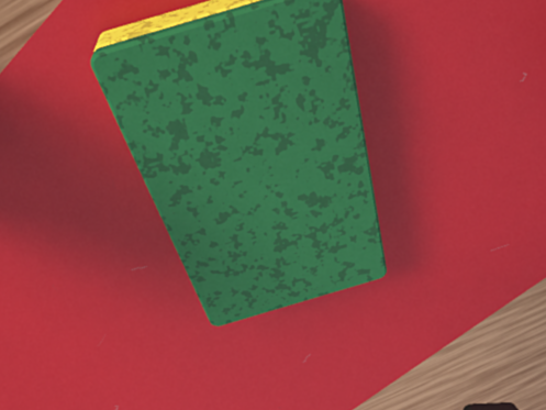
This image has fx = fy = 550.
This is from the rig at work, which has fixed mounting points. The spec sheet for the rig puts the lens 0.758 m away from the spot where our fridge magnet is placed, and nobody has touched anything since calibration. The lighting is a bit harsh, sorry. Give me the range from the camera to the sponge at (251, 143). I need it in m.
around 0.179 m

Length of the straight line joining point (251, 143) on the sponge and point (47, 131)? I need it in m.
around 0.072 m

